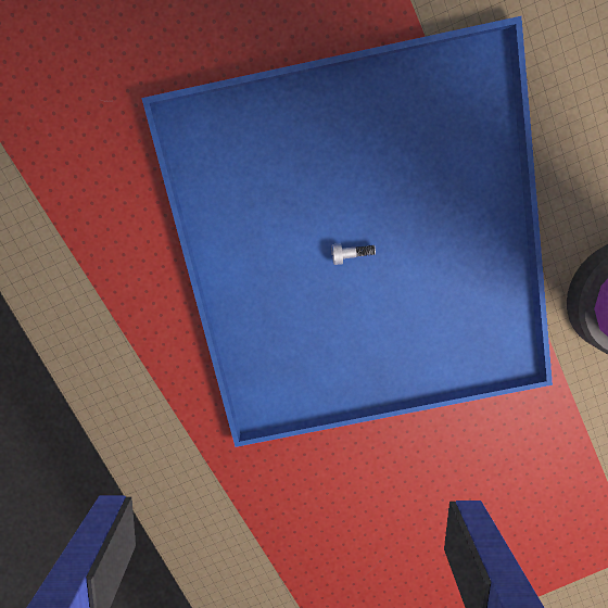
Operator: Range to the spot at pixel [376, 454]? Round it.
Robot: ~44 centimeters.
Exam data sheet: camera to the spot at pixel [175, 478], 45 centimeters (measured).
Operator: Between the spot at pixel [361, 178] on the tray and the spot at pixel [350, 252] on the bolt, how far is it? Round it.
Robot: ~5 centimeters.
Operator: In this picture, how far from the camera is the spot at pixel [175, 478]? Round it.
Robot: 45 centimeters.
